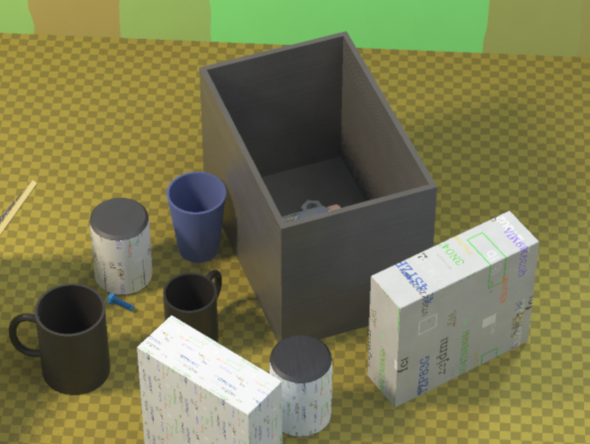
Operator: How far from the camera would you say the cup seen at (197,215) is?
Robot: 285 centimetres.
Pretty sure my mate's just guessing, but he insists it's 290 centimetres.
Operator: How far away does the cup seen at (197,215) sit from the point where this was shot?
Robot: 285 centimetres.
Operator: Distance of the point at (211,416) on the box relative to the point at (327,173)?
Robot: 57 centimetres.
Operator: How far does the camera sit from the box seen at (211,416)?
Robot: 256 centimetres.
